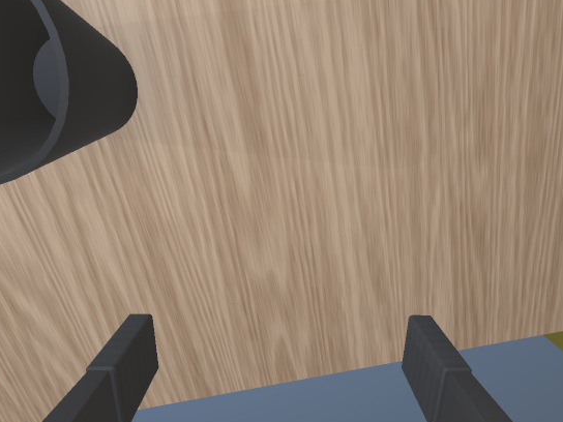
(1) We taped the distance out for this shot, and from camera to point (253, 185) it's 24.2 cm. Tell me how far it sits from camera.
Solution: 24.2 cm
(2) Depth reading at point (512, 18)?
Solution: 21 cm
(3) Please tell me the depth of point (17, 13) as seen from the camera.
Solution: 17 cm
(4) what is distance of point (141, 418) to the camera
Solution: 135.3 cm
